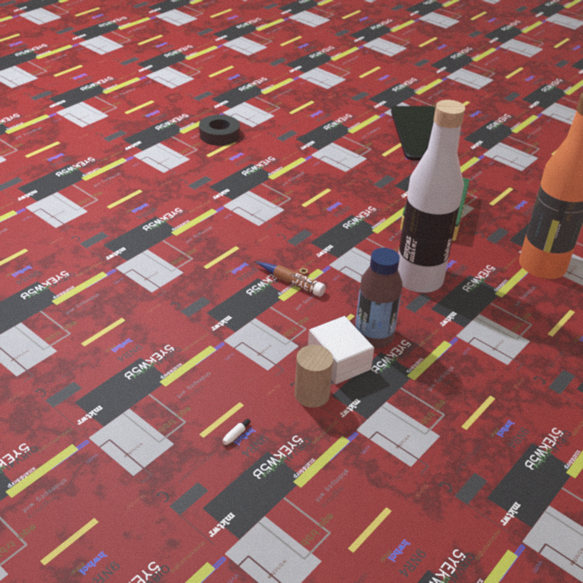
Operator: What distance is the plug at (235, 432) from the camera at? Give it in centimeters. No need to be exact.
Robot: Approx. 78 cm.
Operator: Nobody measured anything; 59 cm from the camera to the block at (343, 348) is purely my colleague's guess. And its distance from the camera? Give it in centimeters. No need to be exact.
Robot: Approx. 83 cm.
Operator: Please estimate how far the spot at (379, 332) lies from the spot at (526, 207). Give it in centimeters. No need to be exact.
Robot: Approx. 37 cm.
